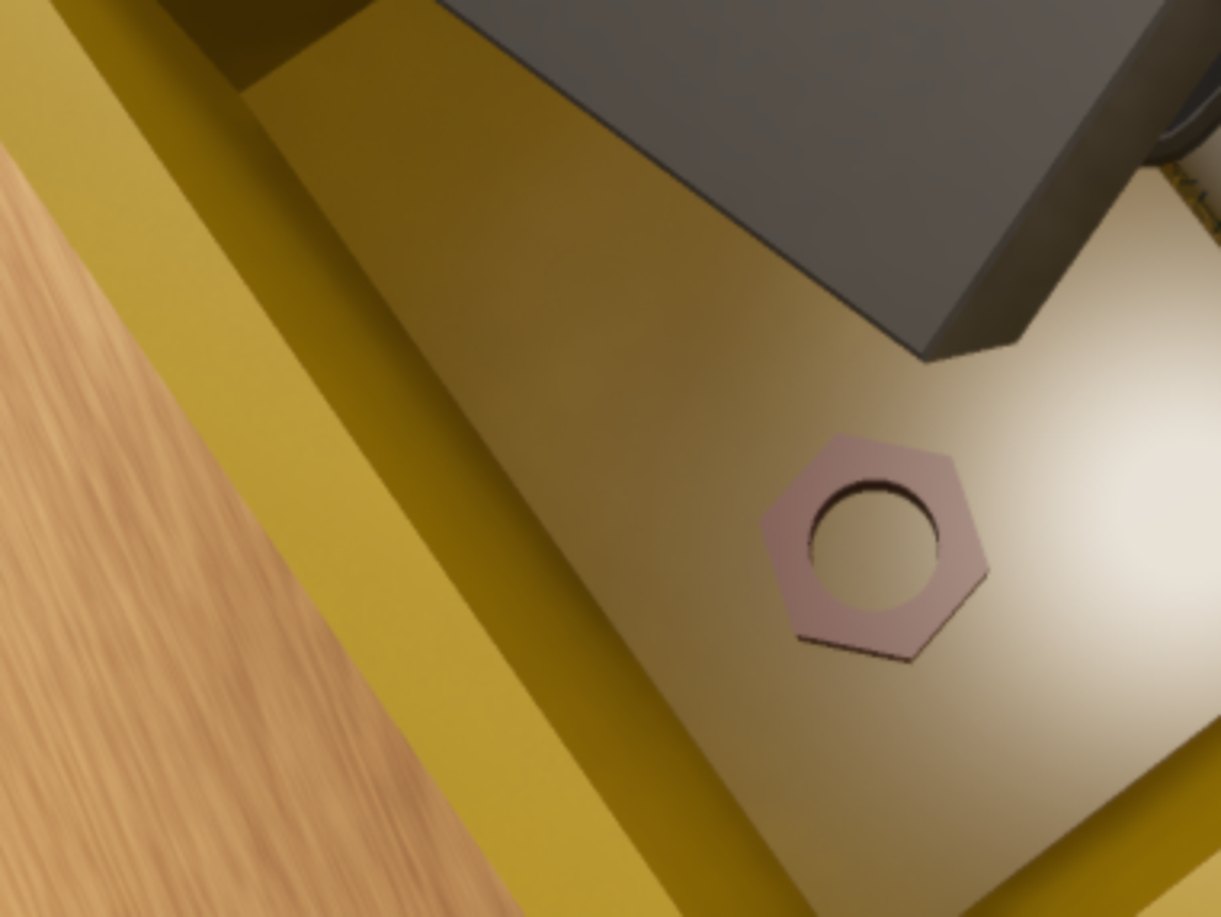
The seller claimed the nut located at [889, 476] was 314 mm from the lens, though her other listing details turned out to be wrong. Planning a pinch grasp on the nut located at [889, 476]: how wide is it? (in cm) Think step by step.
Depth: about 42.7 cm
Opposite edges: (780, 579), (969, 516)
Apparent size = sqrt((969 - 780)^2 + (579 - 516)^2) = 199 px
Focal length: about 2730 px
True size = depth * apparent size / focal length = 42.7 * 199 / 2730 = 3.1 cm
